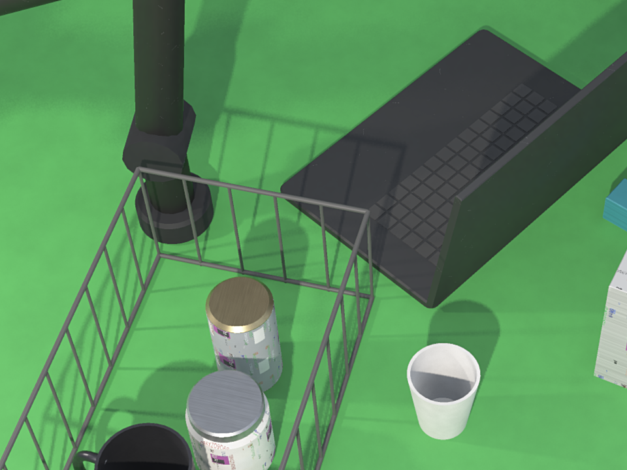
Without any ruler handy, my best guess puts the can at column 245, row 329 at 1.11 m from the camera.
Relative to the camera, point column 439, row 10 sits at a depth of 1.82 m.
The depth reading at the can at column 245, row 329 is 1.4 m.
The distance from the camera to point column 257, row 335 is 1.41 m.
